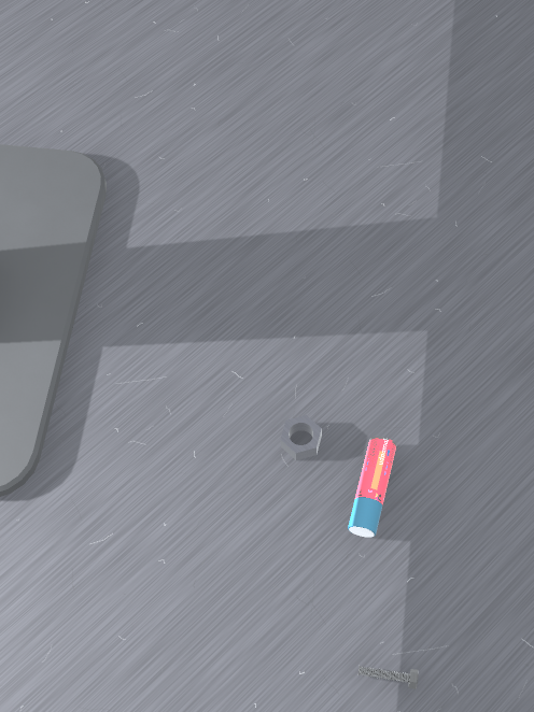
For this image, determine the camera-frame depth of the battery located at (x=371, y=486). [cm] 53.9 centimetres
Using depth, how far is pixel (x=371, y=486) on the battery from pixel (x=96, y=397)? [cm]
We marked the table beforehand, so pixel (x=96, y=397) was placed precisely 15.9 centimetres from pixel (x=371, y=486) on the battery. 15.9 centimetres
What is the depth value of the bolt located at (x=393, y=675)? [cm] 50.9 centimetres
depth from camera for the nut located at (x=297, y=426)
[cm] 57.1 centimetres
